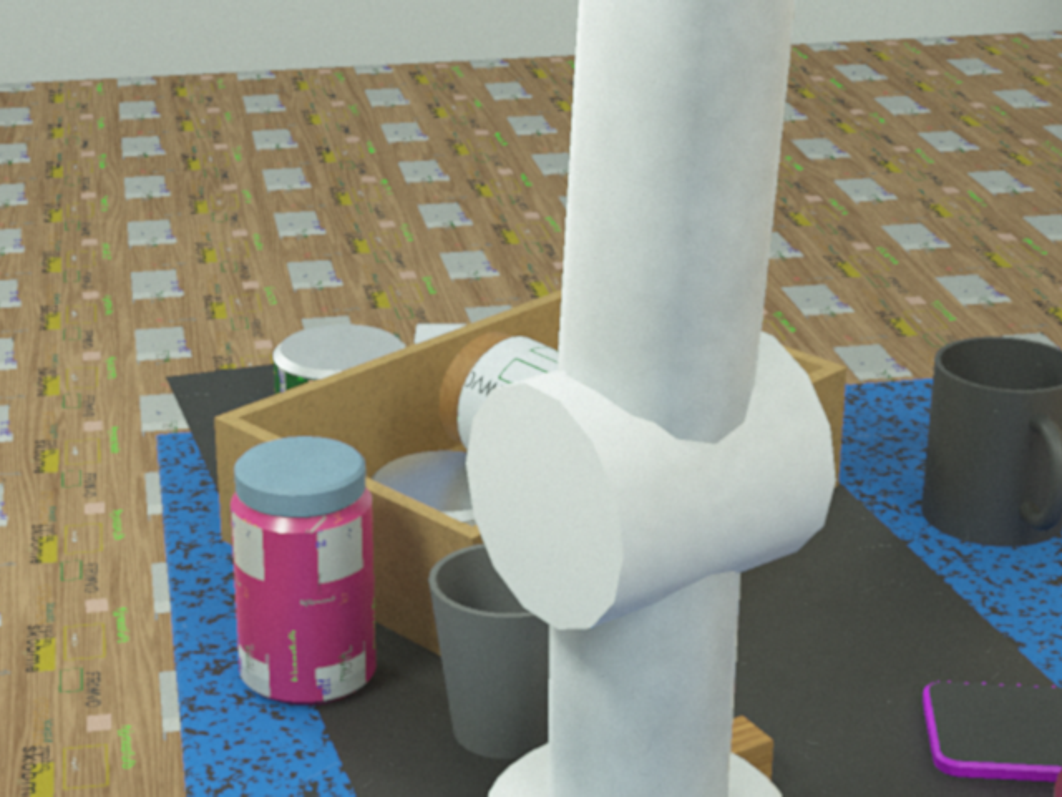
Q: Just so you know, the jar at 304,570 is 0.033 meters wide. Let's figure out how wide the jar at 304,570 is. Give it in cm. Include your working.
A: True size = 3.3 cm (from the question)
There's nothing to calculate: the width is 3.3 cm.
